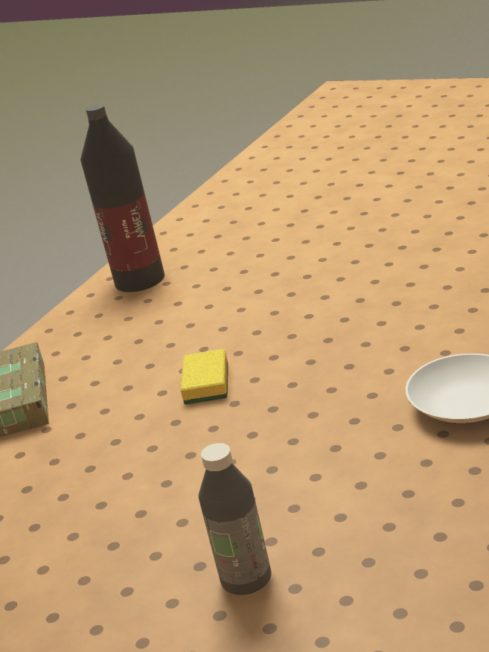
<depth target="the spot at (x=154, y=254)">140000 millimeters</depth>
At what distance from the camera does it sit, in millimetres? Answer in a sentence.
It looks closer to 1843 millimeters, so I'd double-check that 140000 millimeters.
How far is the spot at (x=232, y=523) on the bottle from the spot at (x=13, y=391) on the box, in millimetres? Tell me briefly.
roughly 546 millimeters
